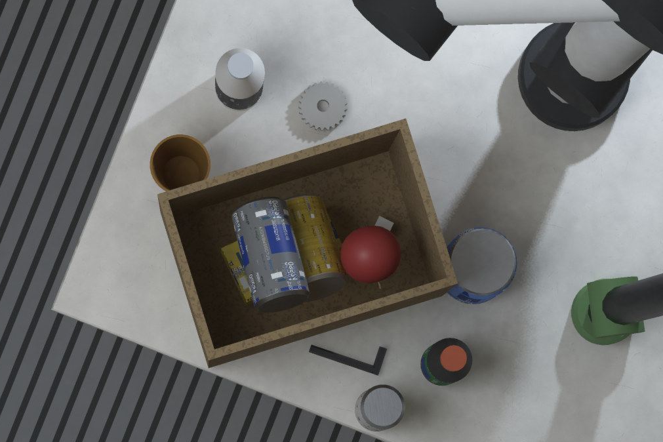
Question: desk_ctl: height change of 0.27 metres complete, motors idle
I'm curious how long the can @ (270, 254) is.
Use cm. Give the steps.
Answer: Distance from the camera: about 325.5 cm
Endpoints: (256, 198), (284, 310)
Size in the image = sqrt((284 - 256)^2 + (310 - 198)^2) = 115 px
Focal length: about 2810 px
Real size = distance from the camera * size in the image / focal length = 325.5 * 115 / 2810 = 13.3 cm
